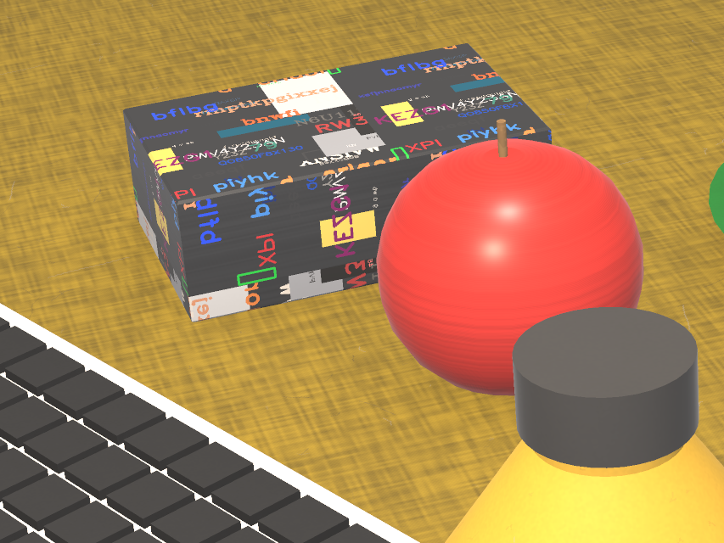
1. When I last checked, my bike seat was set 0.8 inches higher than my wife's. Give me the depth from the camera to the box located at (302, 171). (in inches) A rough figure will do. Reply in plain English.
Depth: 29 inches.
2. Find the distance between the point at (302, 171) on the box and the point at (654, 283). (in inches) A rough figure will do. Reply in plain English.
It's about 4 inches.
